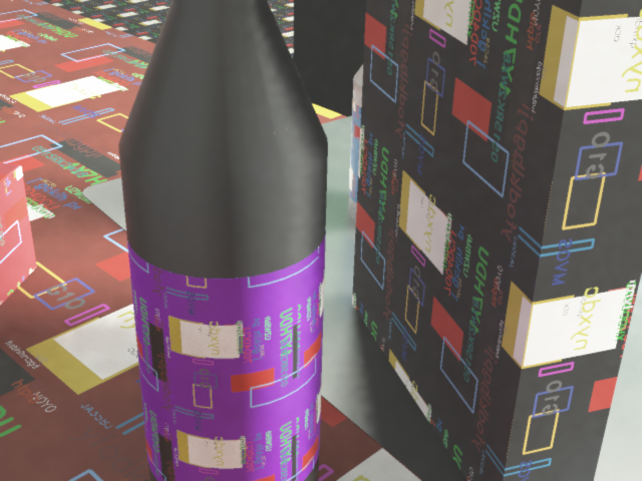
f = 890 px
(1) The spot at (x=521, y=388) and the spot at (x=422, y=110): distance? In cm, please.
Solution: 13.9
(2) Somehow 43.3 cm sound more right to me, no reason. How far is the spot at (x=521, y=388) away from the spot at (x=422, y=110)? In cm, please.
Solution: 13.9
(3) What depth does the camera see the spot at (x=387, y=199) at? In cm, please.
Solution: 48.5
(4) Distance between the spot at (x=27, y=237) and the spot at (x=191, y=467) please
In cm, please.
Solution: 28.3
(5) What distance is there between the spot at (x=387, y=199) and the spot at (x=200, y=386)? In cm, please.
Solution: 18.7
